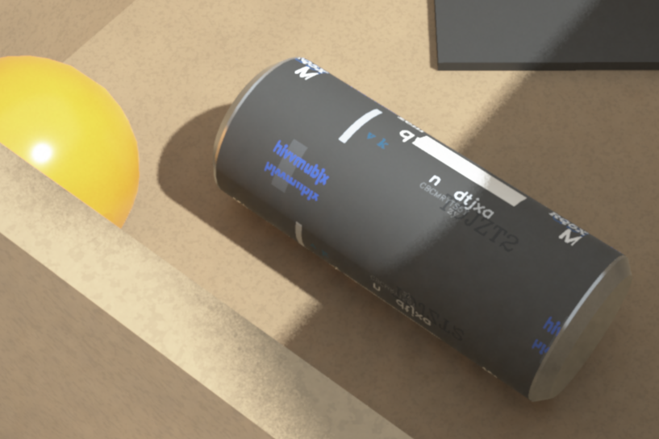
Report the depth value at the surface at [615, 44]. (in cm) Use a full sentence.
The camera depth at the surface at [615, 44] is 48 centimeters.
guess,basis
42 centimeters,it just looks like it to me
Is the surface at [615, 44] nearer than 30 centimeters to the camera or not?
Nope.
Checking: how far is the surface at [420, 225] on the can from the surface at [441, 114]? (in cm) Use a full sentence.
The straight-line distance between the surface at [420, 225] on the can and the surface at [441, 114] is 9 centimeters.
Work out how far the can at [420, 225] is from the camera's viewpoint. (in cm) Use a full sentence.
The depth of the can at [420, 225] is 38 centimeters.
